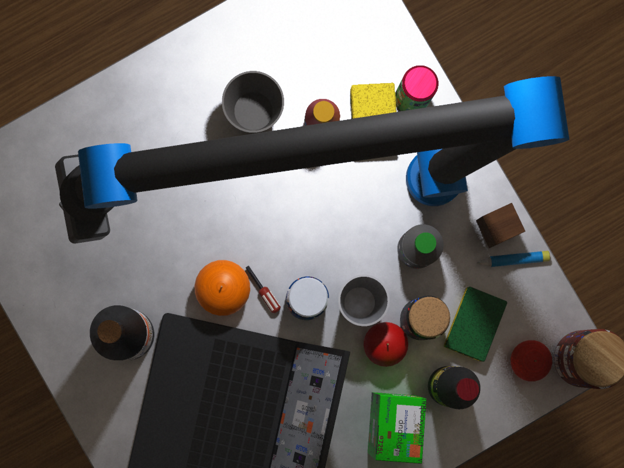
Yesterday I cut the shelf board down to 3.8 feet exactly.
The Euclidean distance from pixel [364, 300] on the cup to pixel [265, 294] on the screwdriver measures 0.5 feet.
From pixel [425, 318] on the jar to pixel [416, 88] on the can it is 1.1 feet.
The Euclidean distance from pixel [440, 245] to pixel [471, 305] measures 0.4 feet.
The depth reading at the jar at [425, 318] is 7.2 feet.
